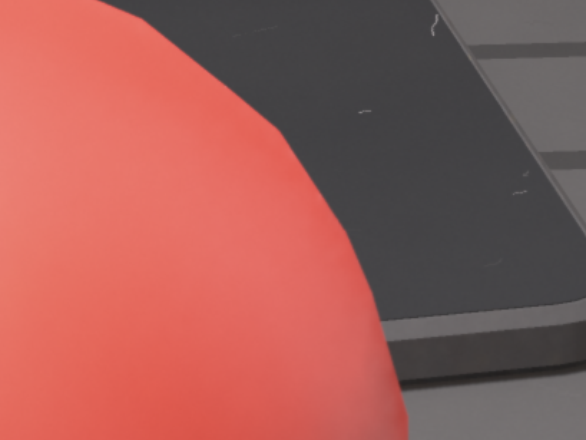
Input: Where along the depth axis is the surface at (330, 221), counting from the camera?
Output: 0.17 m
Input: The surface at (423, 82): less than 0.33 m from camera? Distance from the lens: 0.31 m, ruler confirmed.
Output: yep
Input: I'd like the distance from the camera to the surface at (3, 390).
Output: 0.13 m
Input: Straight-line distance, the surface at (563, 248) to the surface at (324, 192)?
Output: 0.03 m
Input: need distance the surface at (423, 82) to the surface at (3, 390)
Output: 0.19 m
